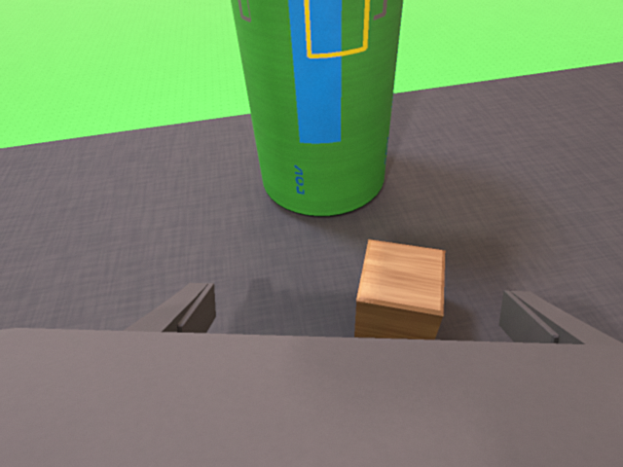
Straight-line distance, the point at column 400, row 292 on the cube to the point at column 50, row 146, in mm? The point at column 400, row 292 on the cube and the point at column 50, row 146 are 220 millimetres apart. 220 millimetres.
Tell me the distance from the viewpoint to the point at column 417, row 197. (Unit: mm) About 187 millimetres.
